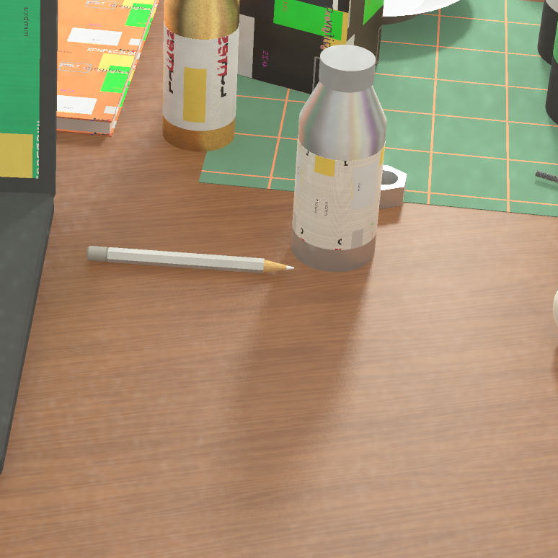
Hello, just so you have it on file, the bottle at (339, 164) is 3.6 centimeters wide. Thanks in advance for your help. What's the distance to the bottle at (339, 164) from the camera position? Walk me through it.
Actual size = 3.6 cm (as stated)
Endpoints: (296, 154), (383, 161)
Apparent size = √((383 - 296)² + (161 - 154)²) = 87 px
Focal length ≈ 1760 px
Depth = focal length × actual size / apparent size = 1760 × 3.6 / 87 = 72.8 cm
